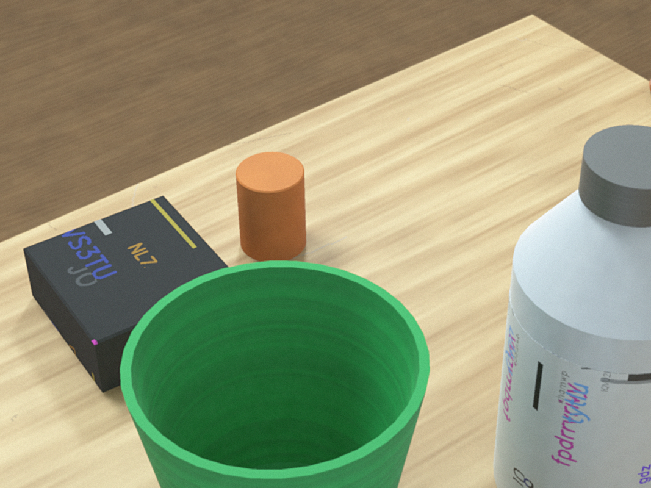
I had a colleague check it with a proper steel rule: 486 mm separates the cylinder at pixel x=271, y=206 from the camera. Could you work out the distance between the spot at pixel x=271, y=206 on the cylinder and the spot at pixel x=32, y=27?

It comes to 1929 mm.

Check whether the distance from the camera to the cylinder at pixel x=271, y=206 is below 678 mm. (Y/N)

Y

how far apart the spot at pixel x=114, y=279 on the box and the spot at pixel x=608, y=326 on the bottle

183 mm

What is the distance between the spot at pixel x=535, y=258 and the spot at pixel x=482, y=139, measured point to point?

205 mm

